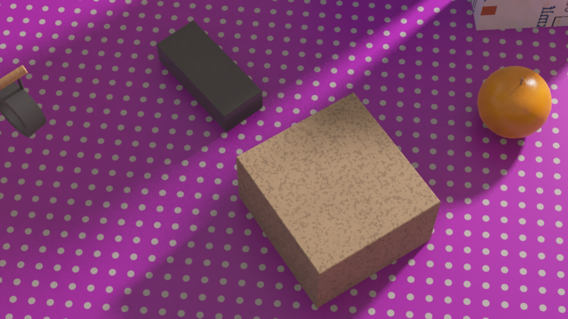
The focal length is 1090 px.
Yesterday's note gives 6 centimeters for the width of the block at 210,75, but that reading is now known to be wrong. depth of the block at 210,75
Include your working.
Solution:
True span ~ 5.7 cm
Edges: (190, 93), (229, 57)
Span in the image = sqrt((229 - 190)**2 + (93 - 57)**2) = 53 px
Depth = focal length * true span / span in the image = 1090 * 5.7 / 53 = 117.2 cm
